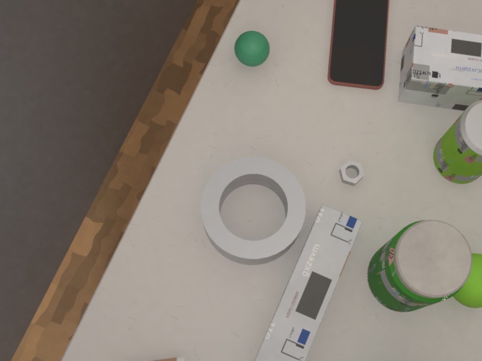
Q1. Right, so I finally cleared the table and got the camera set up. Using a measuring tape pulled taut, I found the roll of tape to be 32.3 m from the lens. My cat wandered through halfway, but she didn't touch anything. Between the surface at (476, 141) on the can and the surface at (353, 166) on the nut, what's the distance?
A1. Straight line: 6.3 in.

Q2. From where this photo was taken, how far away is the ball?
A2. Its depth is about 33.7 in.

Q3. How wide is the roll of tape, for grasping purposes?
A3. Roughly 4.5 in.

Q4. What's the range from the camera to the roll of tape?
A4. It looks closer to 32.3 in, so I'd double-check that 32.3 m.

